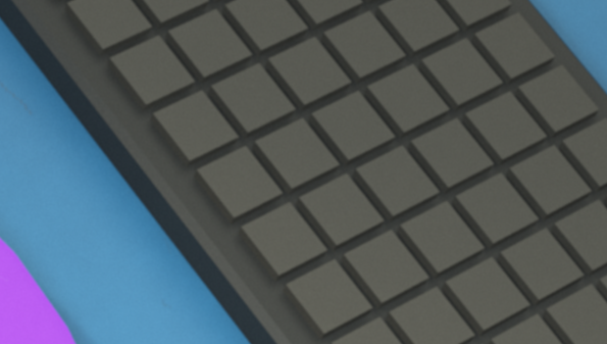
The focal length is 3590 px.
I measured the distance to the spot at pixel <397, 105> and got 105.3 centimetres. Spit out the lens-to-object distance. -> 105.3 centimetres
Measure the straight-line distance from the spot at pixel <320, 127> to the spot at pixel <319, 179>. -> roughly 1.7 centimetres
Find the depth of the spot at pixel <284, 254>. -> roughly 101.2 centimetres
